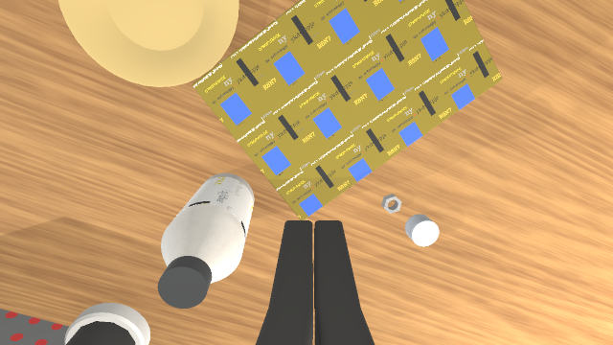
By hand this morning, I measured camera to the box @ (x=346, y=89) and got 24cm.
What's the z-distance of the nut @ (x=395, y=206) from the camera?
It's 35.8cm away.
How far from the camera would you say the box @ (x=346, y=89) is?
That's given as 24cm.
